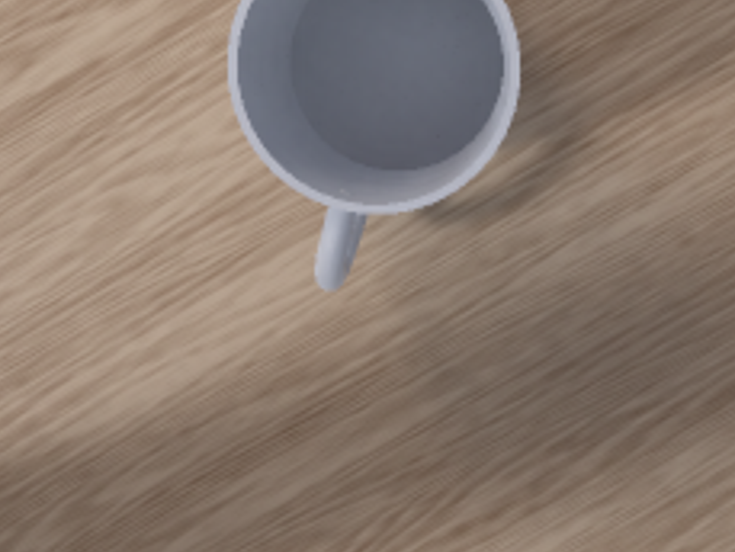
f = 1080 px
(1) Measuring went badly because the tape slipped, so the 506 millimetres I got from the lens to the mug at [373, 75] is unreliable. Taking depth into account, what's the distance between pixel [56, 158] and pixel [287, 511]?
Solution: 176 millimetres.
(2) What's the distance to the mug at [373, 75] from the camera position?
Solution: 430 millimetres.
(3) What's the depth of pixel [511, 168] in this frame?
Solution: 436 millimetres.
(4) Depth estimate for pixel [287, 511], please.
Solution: 477 millimetres.
